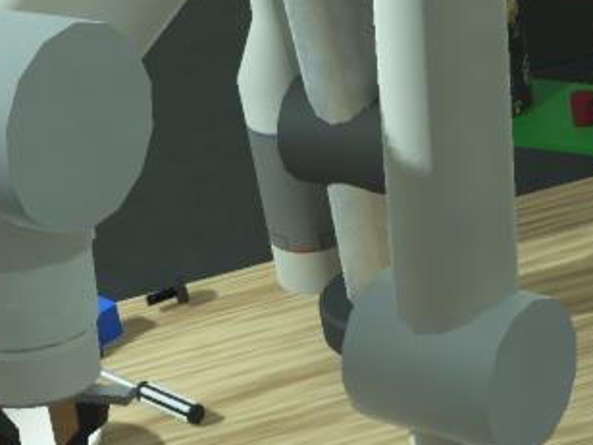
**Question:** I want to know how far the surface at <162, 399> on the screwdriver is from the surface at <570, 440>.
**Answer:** 0.321 m.

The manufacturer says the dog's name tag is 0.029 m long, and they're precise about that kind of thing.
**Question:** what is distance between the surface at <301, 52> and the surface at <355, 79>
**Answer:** 0.045 m.

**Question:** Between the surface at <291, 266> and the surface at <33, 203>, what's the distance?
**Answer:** 0.855 m.

